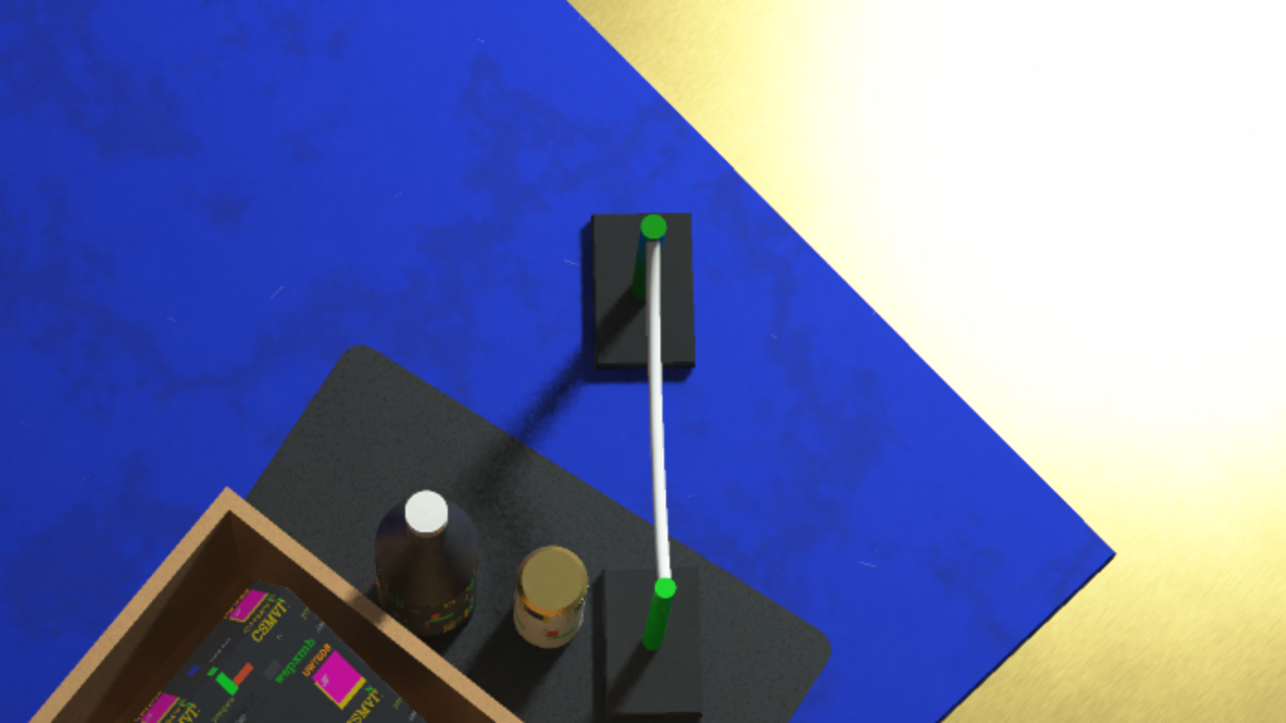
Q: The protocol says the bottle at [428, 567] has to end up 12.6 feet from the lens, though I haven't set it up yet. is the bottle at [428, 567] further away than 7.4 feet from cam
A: Yes.
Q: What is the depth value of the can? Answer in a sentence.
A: The z-distance from the camera to the can is 11.2 feet.
